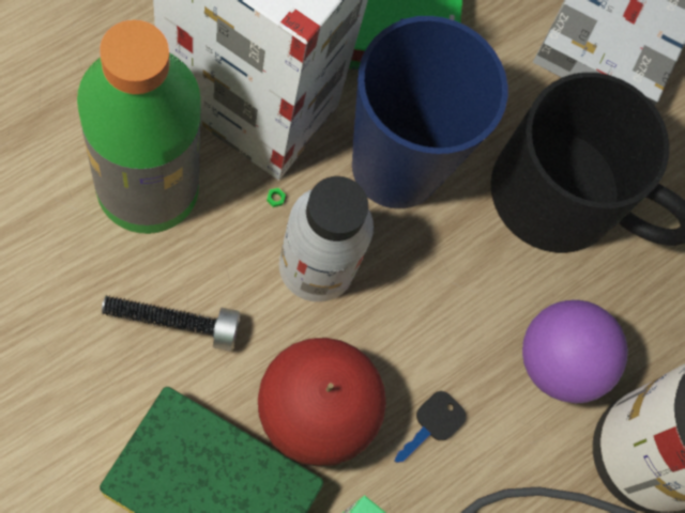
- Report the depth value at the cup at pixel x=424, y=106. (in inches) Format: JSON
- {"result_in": 26.1}
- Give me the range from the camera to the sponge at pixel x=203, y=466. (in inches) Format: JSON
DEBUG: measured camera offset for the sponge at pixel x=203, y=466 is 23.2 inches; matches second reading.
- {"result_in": 23.2}
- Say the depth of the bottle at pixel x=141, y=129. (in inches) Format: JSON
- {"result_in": 21}
